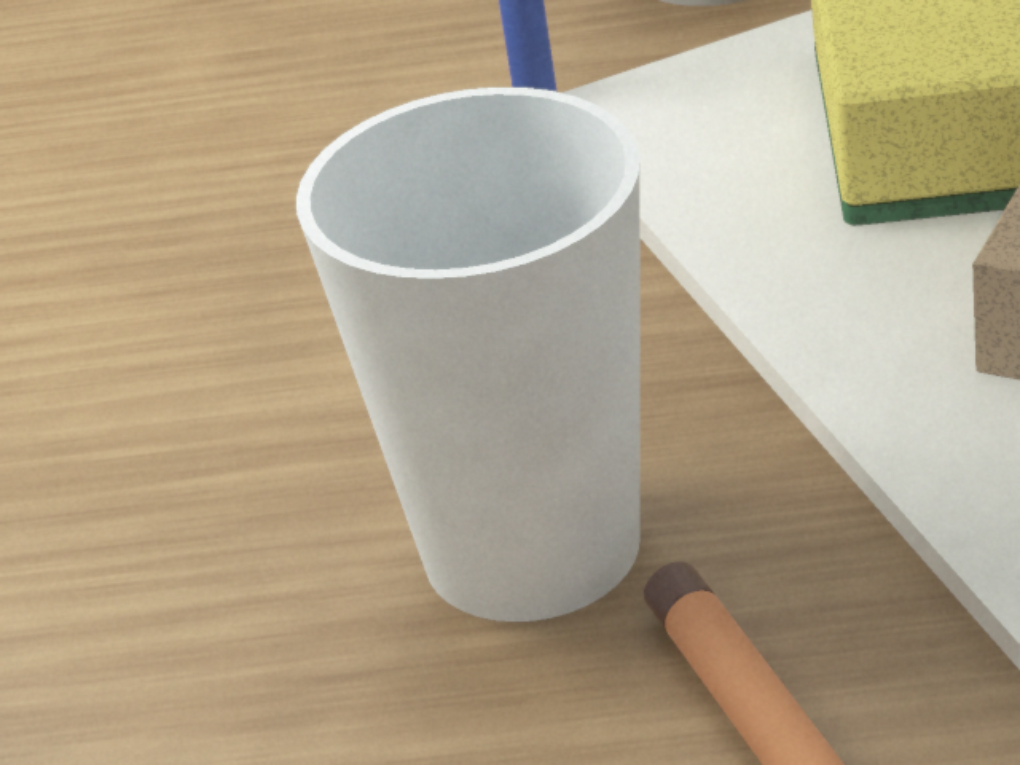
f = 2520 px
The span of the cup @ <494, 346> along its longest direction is 12 centimetres.
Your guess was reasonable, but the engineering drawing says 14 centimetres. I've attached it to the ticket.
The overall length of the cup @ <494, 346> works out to 14 centimetres.
